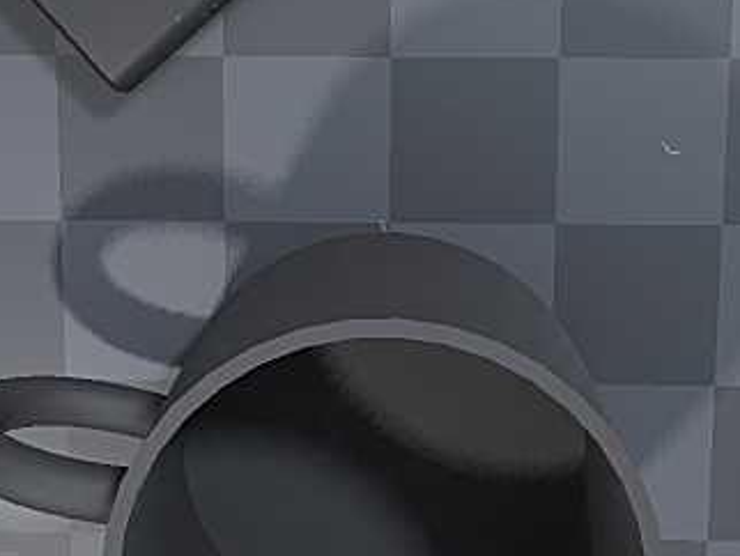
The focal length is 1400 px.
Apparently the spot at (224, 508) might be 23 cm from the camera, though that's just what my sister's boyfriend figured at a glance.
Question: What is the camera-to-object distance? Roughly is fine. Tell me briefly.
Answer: About 30 cm.

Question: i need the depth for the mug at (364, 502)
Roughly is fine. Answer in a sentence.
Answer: The camera is 30 cm from the mug at (364, 502).

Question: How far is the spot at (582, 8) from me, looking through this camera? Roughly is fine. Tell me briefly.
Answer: Estimated at 28 cm.

